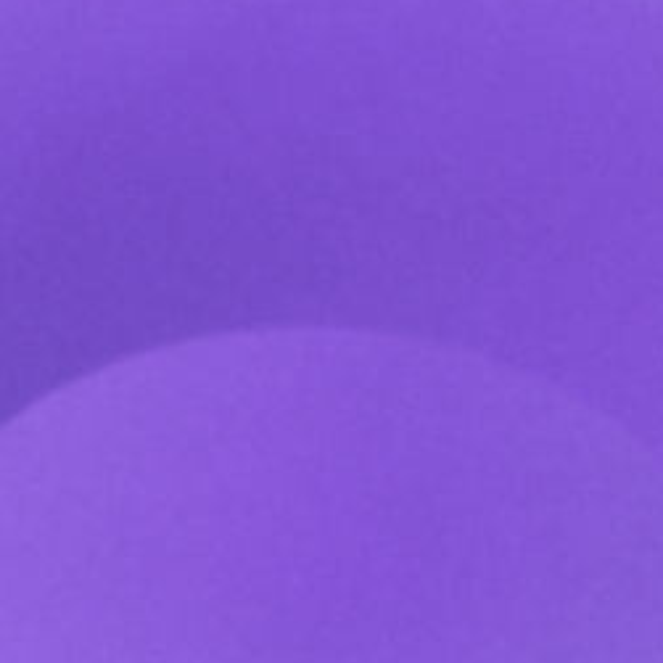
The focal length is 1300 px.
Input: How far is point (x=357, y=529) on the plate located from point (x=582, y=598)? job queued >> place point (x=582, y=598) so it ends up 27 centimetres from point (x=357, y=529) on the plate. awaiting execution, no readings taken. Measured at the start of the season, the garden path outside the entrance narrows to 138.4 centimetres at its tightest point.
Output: 2.3 centimetres
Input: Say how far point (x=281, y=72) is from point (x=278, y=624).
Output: 5.6 centimetres
